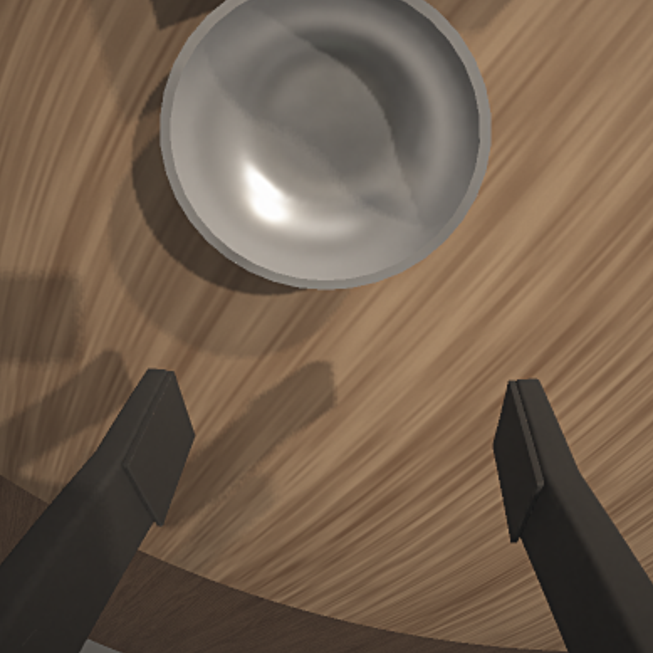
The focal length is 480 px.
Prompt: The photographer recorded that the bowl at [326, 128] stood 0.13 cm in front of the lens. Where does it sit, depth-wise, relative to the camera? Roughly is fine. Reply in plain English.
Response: About 0.13 m, going by the photo. Is 0.13 cm a typo?

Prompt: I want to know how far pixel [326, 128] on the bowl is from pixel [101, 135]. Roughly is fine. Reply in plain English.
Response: 0.08 m

